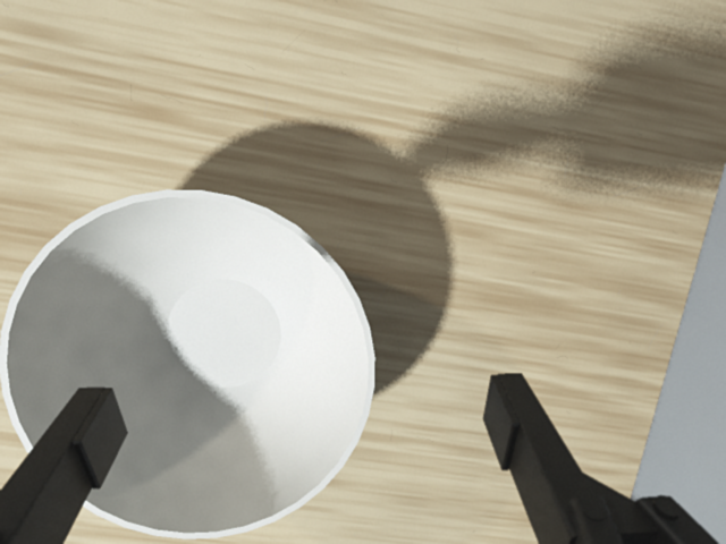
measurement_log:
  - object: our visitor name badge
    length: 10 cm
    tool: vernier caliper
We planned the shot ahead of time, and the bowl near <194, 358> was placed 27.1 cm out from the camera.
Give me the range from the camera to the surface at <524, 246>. The depth is 27.9 cm.
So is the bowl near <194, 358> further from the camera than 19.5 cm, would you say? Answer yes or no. yes
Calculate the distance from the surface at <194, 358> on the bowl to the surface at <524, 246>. It comes to 20.8 cm.
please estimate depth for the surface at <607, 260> The depth is 28.4 cm.
